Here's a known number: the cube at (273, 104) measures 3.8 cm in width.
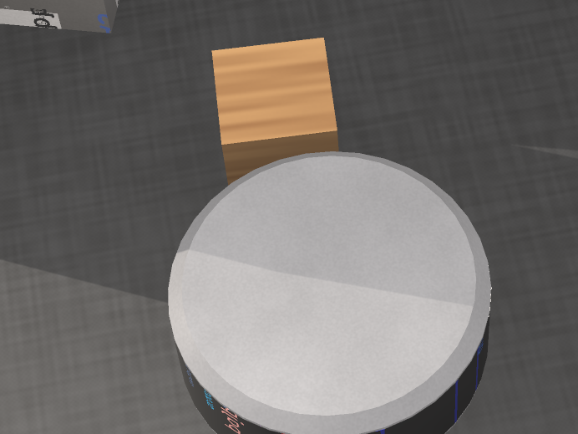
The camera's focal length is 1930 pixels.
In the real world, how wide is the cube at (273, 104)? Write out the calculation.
True size = 3.8 cm (your figure)
No estimate is needed, so the answer is 3.8 cm.
